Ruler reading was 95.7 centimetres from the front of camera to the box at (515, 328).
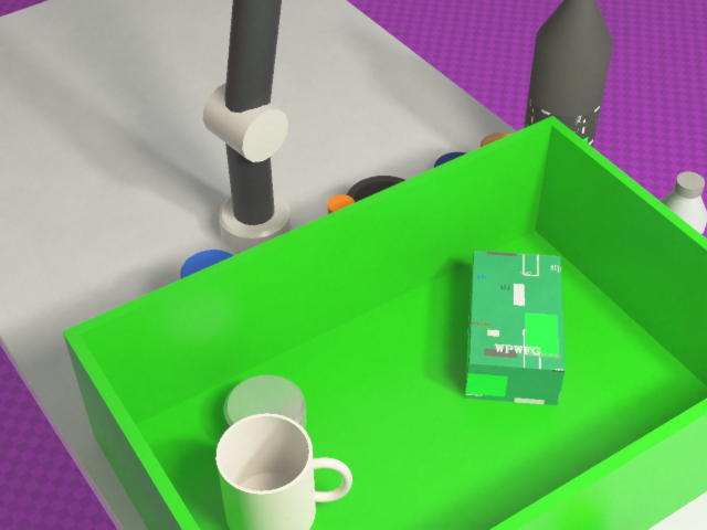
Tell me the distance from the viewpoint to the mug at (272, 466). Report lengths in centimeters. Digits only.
90.3
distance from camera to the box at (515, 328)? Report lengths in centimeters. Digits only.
95.7
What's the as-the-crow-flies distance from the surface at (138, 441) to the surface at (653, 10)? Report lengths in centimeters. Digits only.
188.3
